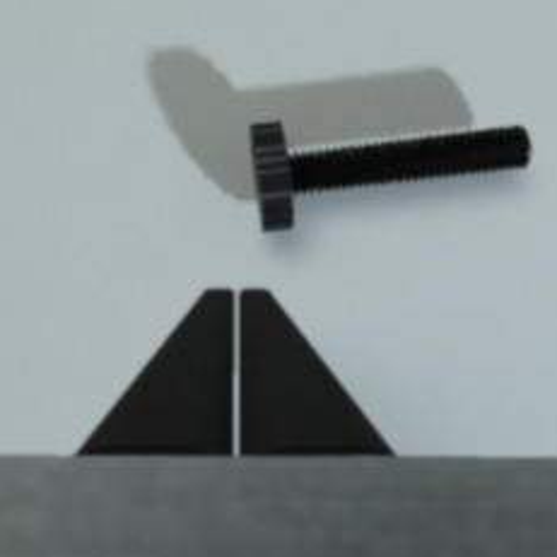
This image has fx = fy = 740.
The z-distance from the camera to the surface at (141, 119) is 8 inches.
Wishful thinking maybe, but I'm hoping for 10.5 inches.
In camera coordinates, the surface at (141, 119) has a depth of 8 inches.
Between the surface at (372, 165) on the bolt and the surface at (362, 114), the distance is 1 inch.
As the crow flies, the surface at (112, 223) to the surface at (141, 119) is 1.2 inches.
